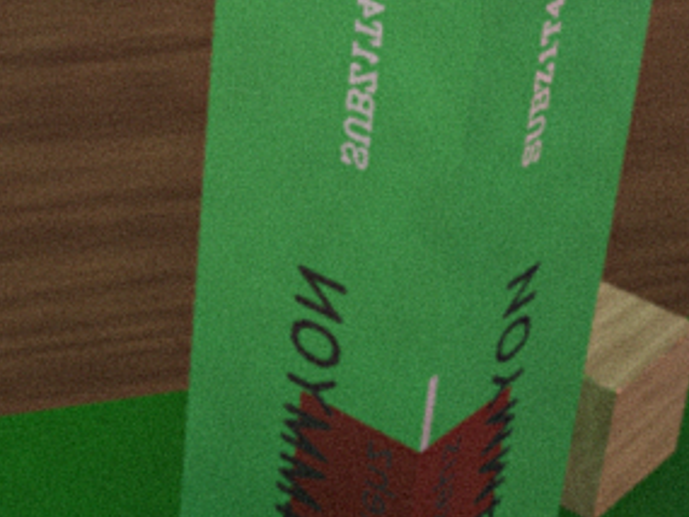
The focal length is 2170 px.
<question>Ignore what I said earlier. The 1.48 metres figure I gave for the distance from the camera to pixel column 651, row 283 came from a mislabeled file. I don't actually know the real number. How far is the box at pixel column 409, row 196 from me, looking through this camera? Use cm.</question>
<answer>Maybe 49.4 cm.</answer>
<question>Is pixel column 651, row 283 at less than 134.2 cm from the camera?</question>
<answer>yes</answer>
